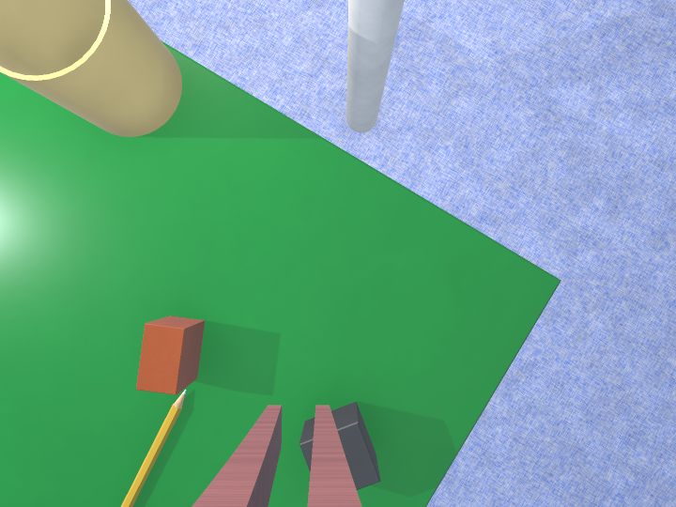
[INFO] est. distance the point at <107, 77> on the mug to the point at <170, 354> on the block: 7.5in
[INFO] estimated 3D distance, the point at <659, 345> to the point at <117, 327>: 55.3in
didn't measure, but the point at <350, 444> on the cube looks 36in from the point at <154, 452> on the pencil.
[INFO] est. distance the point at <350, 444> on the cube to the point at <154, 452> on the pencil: 6.5in
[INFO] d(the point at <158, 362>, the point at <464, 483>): 45.9in
